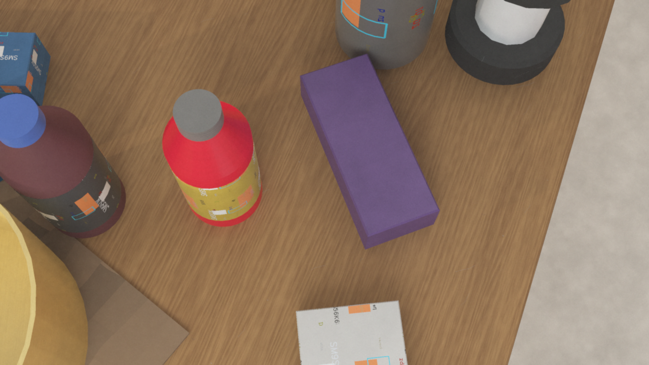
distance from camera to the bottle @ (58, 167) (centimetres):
46.9
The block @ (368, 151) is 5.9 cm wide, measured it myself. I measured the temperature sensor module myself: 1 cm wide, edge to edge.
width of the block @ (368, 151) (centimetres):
5.9
